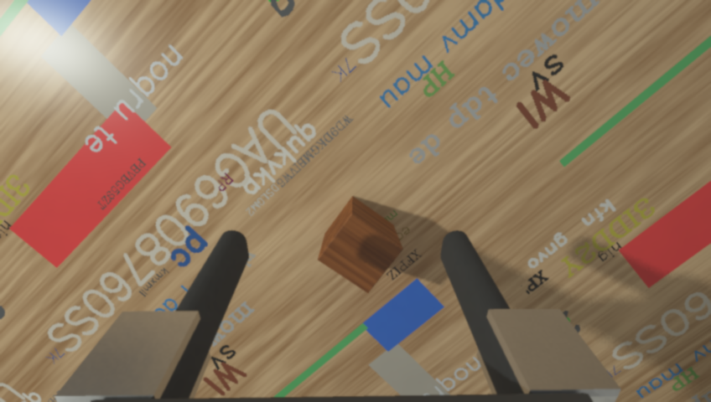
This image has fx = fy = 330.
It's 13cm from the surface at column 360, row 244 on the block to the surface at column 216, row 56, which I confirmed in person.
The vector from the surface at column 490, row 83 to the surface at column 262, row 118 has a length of 13.1cm.
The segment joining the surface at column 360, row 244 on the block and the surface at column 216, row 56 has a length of 13cm.
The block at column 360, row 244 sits 16.2cm from the camera.
